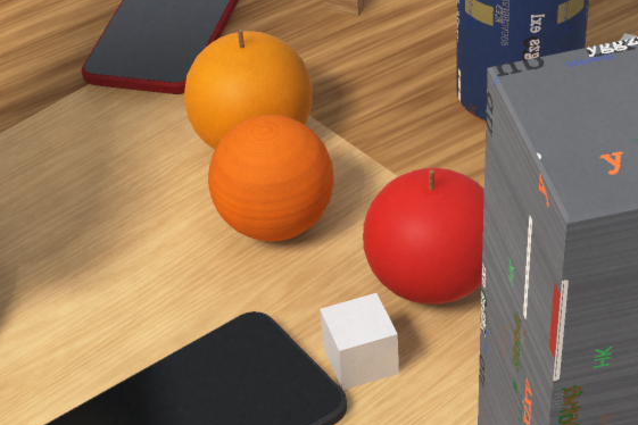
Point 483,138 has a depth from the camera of 753 millimeters.
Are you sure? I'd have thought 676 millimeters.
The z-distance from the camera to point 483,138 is 753 millimeters.
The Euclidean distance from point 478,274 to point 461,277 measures 10 millimeters.
